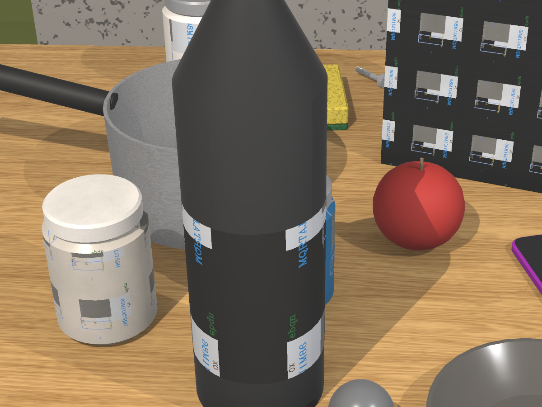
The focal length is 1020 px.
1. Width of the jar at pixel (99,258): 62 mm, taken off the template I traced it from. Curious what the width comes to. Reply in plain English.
62 mm wide.
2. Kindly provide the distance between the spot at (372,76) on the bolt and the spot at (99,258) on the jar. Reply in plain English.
I get 410 mm.
